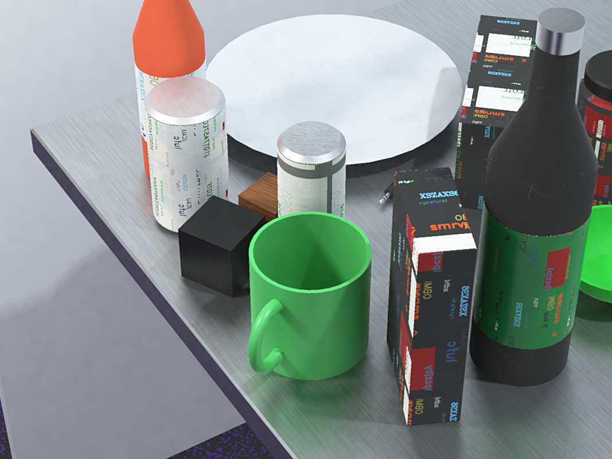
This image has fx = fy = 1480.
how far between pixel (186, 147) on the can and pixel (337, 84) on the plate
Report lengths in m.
roughly 0.268 m
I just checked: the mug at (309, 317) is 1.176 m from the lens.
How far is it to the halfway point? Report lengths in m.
That comes to 0.588 m.
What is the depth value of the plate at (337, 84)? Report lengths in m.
The camera is 1.537 m from the plate at (337, 84).
